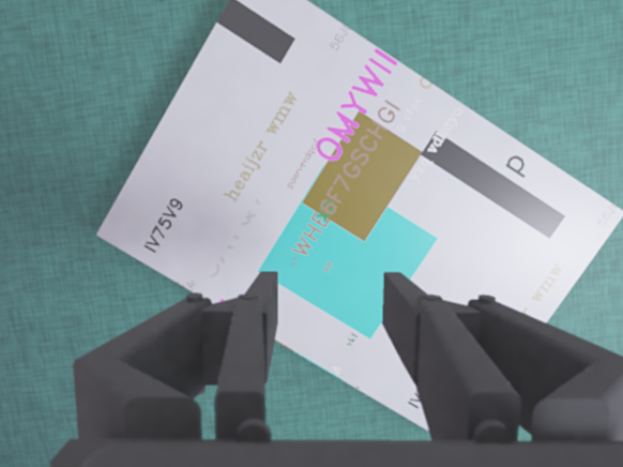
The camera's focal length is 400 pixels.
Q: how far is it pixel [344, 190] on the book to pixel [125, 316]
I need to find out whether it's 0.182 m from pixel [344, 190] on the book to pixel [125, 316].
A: Roughly 0.153 m
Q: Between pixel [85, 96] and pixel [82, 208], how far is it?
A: Roughly 0.064 m
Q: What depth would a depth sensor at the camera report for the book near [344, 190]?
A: Roughly 0.215 m
